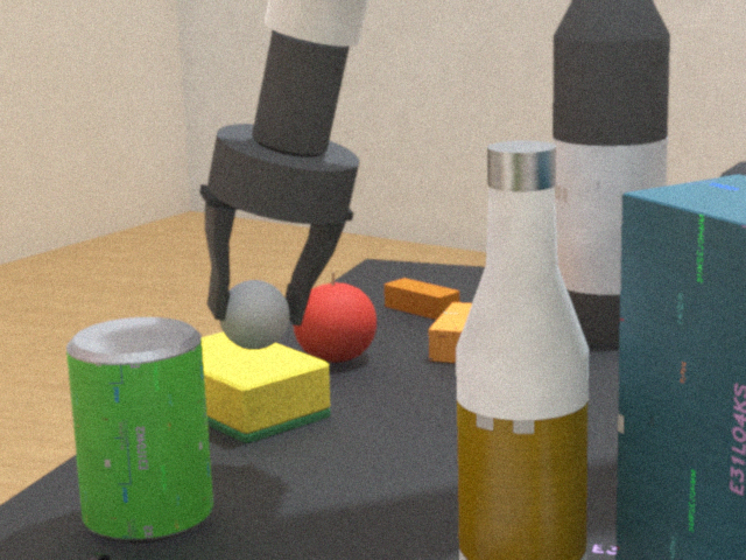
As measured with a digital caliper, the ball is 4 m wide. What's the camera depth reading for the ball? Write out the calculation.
4 m can't be right, so I'll go by the picture.
True size: about 3.7 cm
Edges: (229, 306), (287, 325)
Size in the image = sqrt((287 - 229)^2 + (325 - 306)^2) = 61 px
Focal length: about 1370 px
Depth = focal length * true size / size in the image = 1370 * 3.7 / 61 = 83.1 cm
